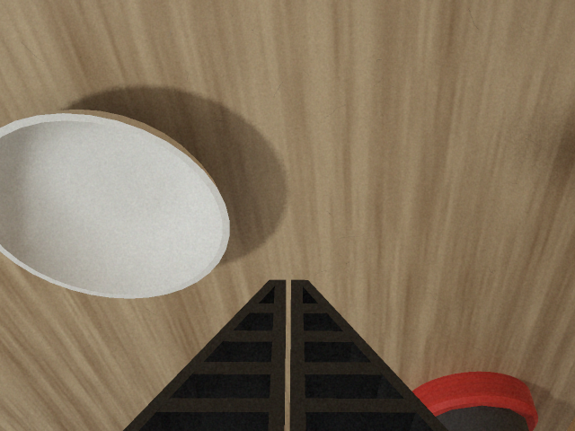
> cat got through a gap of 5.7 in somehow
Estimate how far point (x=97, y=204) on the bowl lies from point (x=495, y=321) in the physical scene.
About 9 in
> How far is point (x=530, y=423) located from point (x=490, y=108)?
About 9.8 in
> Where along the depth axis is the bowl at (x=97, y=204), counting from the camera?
About 10 in
